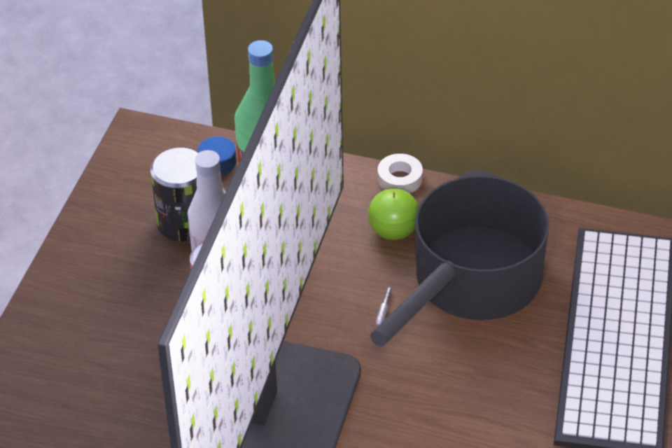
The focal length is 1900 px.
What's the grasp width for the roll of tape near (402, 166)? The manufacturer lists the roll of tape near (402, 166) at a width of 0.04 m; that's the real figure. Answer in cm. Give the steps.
True span = 4.0 cm (your figure)
No estimate is needed, so the answer is 4.0 cm.
